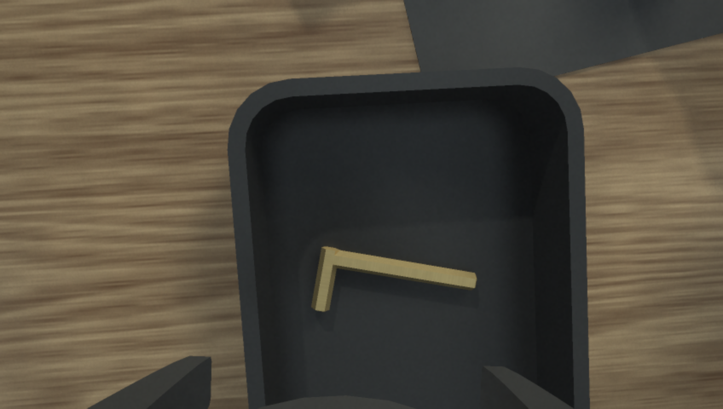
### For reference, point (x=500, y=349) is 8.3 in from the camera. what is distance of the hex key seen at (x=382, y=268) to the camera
7.8 in.

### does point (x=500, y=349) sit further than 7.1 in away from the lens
Yes.

